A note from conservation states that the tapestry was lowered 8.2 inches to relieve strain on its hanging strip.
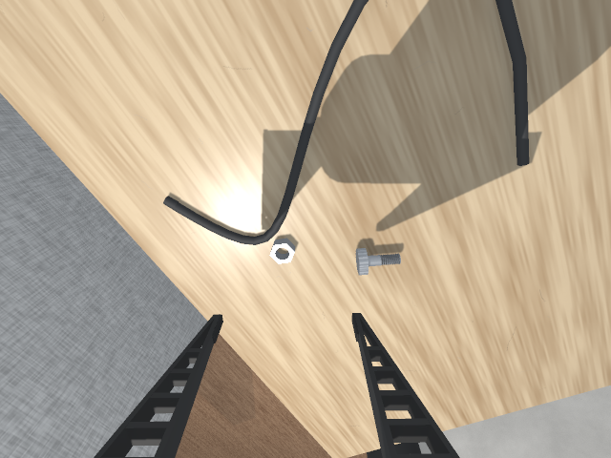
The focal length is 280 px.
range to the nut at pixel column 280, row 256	8.3 inches
